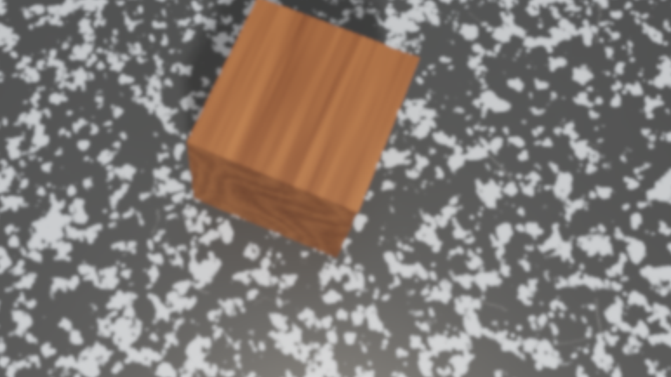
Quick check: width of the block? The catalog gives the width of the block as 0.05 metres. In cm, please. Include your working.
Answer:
True span = 5.0 cm (given)
So the width is 5.0 cm.
